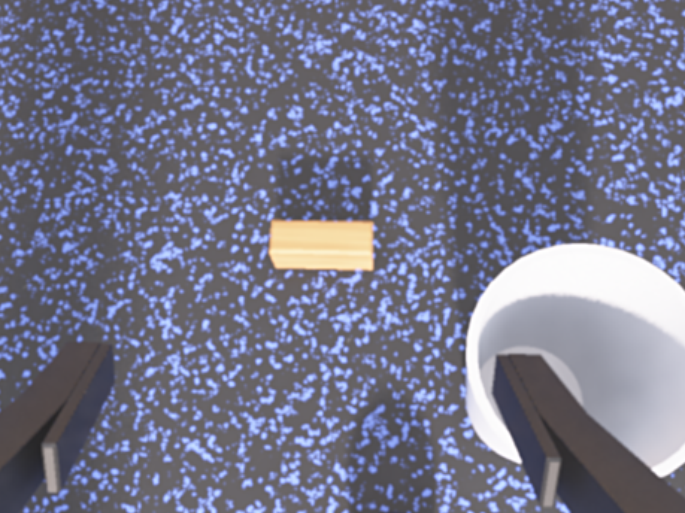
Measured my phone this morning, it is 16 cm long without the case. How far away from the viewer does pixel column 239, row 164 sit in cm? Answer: 38.5
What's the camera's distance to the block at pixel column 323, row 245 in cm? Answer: 34.1
